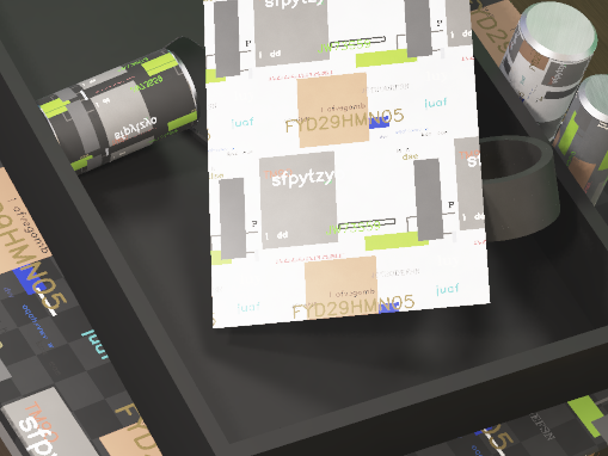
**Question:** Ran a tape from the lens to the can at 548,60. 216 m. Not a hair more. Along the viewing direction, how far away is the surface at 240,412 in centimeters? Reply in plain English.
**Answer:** 201 centimetres from the camera.

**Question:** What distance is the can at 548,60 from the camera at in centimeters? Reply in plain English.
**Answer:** About 216 centimetres, going by the photo. Is 216 m a typo?

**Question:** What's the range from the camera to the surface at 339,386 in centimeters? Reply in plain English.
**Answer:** The surface at 339,386 sits about 205 centimetres away.

